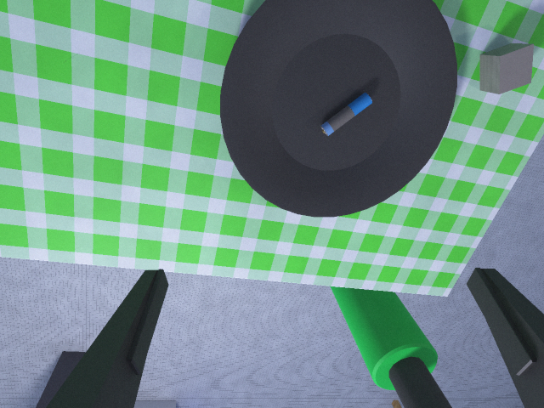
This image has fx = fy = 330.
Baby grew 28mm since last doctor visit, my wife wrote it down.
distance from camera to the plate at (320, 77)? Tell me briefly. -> The depth at the plate at (320, 77) is 260mm.
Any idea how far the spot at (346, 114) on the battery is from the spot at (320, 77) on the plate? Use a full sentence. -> A straight line from the spot at (346, 114) on the battery to the spot at (320, 77) on the plate would be 35mm long.
